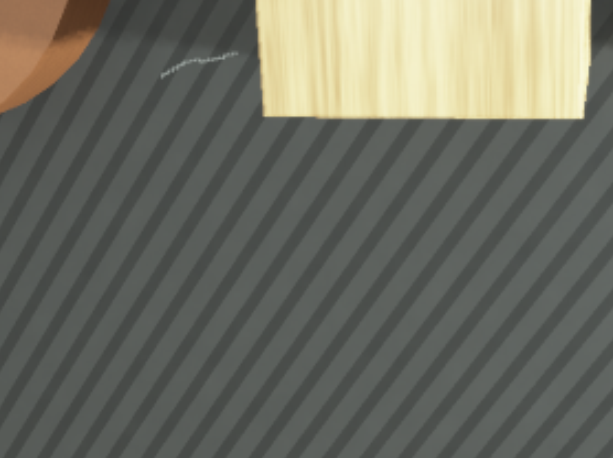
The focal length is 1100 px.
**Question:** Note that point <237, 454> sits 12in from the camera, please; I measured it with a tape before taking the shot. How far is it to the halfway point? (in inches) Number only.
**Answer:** 6

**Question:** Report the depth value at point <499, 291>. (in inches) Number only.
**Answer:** 10.7

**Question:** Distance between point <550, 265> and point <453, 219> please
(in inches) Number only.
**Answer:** 1

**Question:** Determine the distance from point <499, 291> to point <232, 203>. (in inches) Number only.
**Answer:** 2.8

